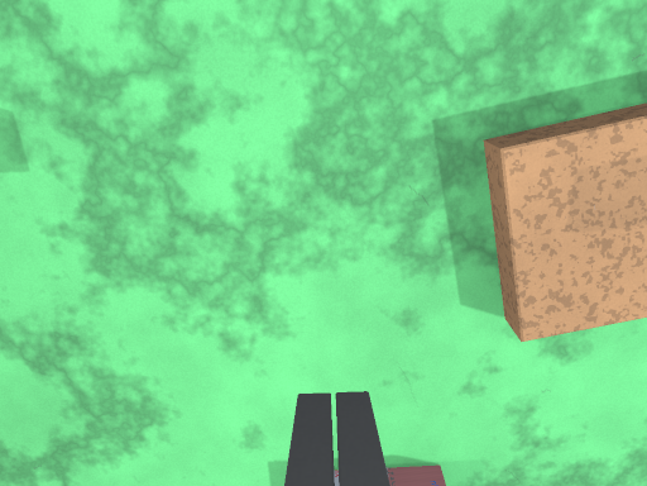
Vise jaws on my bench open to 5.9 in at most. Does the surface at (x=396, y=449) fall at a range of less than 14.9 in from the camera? Yes.
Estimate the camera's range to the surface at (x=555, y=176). Roughly 6.9 in from the viewpoint.
